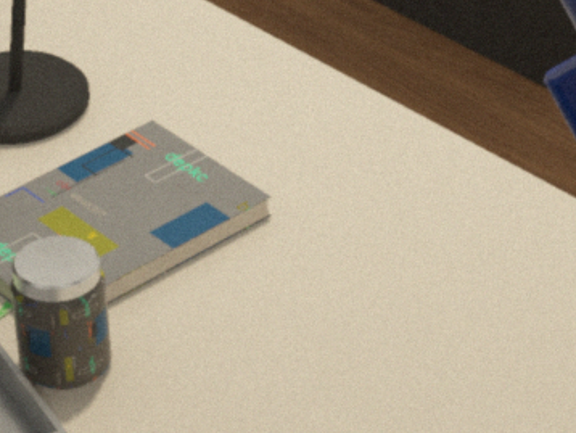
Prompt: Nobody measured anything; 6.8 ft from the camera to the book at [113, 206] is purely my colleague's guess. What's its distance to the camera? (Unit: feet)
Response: Roughly 6.7 ft

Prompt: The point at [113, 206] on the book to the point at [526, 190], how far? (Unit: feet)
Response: Roughly 1.1 ft

